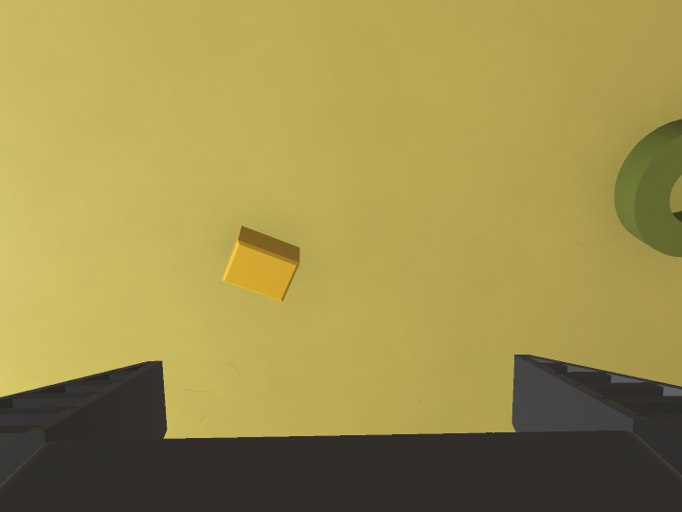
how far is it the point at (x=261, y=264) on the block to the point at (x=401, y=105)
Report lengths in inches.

4

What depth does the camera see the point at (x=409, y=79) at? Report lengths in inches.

10.4

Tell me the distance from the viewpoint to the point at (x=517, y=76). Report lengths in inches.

10.5

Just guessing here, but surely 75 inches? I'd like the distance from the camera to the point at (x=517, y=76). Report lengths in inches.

10.5

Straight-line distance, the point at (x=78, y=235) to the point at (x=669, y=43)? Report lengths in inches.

11.9

